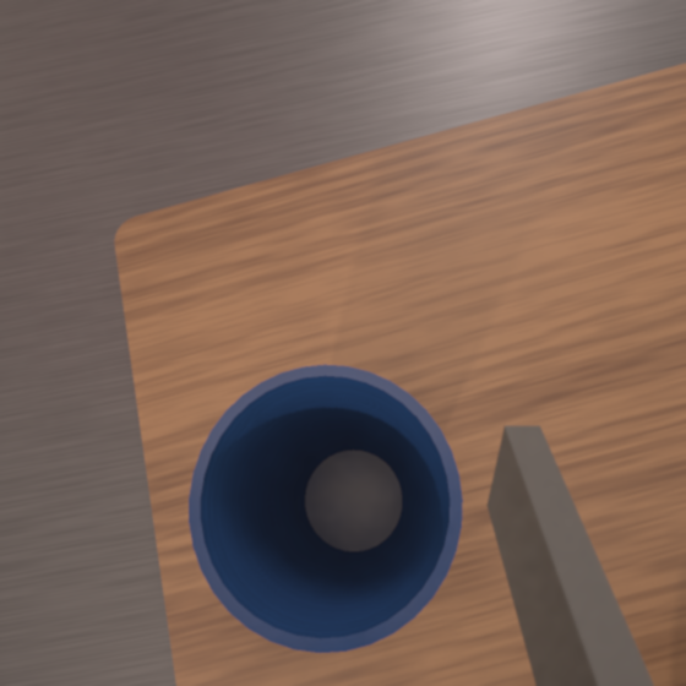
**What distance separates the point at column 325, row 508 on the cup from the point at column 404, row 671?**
0.07m

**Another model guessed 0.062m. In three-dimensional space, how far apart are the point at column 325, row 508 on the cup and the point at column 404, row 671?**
0.07m

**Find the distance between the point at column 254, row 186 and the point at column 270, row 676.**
0.228m

